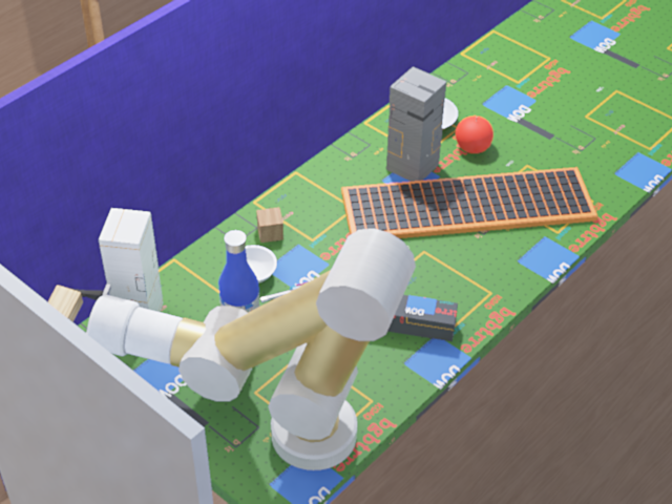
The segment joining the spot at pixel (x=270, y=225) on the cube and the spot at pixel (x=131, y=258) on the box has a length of 1 ft.
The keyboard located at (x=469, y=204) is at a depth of 6.8 ft.
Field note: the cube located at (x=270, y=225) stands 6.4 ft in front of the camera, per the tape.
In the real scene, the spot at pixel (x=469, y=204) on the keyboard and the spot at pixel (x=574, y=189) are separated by 0.6 ft, point to point.
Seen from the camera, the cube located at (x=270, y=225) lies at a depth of 6.4 ft.
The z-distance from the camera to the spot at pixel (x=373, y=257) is 4.6 ft.
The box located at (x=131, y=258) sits 5.6 ft from the camera.
